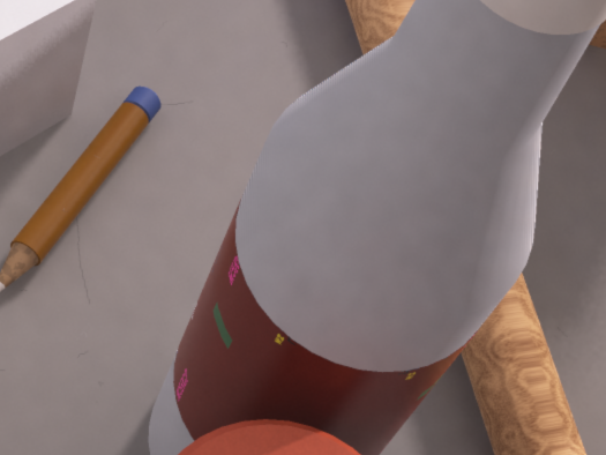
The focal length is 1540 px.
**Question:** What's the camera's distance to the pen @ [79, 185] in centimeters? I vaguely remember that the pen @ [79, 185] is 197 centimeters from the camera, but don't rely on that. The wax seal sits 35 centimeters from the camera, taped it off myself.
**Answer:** 45 centimeters

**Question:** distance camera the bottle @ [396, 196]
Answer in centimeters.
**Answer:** 28.6 centimeters

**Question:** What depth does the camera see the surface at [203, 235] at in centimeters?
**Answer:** 46.4 centimeters

